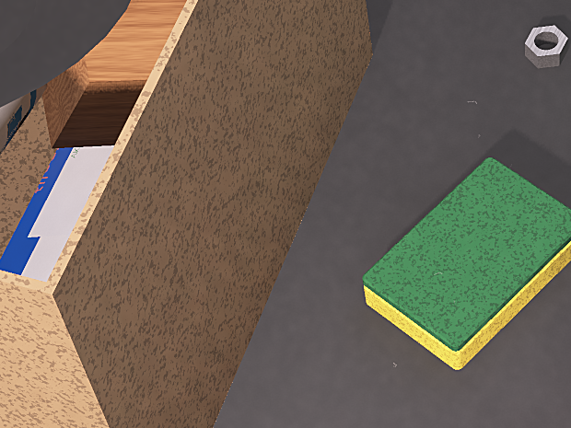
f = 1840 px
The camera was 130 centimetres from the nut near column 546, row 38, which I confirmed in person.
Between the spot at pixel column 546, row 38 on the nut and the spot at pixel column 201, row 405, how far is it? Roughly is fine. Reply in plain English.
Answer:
Straight line: 37 centimetres.
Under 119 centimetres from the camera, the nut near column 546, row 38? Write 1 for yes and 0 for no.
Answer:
0
